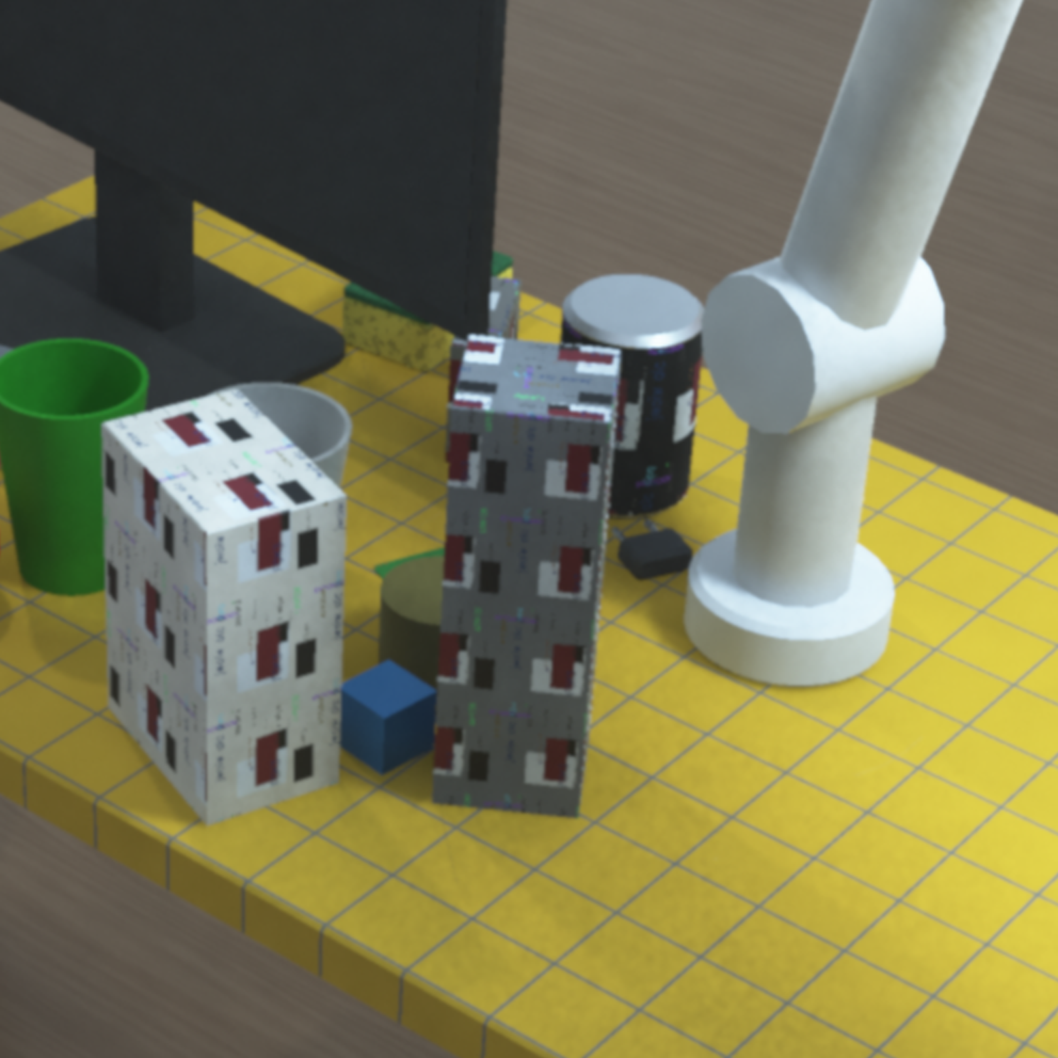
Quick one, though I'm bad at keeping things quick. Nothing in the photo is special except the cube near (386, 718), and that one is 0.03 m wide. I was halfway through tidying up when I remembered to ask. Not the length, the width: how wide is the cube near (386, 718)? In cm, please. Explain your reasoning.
Real size ≈ 3.0 cm (given)
There's nothing to calculate: the width is 3.0 cm.
